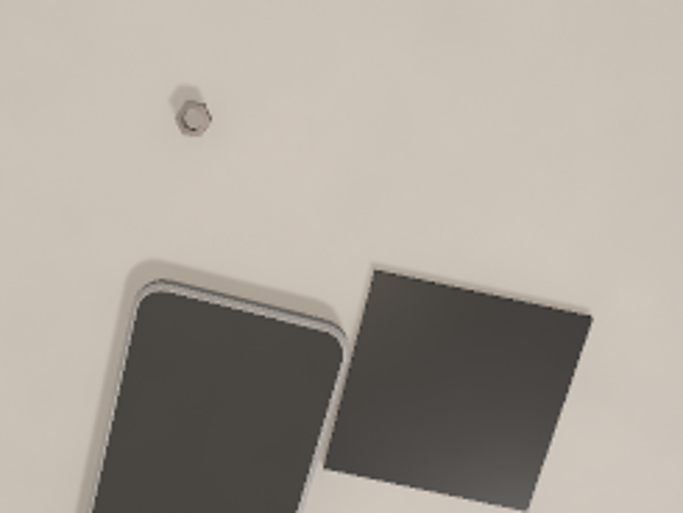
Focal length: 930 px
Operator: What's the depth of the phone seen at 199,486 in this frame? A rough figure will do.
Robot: 30 cm
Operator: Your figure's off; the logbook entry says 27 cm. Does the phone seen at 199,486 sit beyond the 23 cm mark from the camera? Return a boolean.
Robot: True
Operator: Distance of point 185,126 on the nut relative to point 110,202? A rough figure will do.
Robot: 3 cm
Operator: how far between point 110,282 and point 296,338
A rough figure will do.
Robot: 6 cm
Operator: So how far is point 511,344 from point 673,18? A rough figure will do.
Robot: 9 cm
